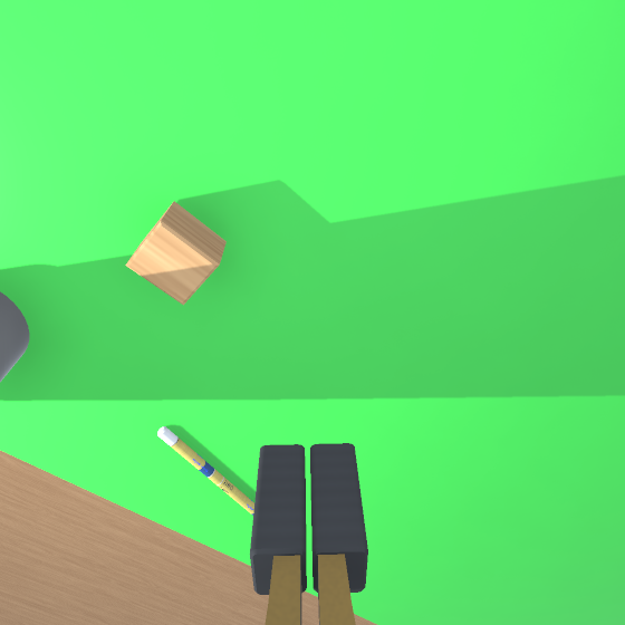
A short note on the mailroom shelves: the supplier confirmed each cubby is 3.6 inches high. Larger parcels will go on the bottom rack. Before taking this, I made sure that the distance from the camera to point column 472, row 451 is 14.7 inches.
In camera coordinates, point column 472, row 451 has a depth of 14.7 inches.
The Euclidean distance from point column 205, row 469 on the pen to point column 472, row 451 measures 8.1 inches.
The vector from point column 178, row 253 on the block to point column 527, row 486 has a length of 13.3 inches.
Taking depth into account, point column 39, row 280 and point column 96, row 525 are 75.2 inches apart.
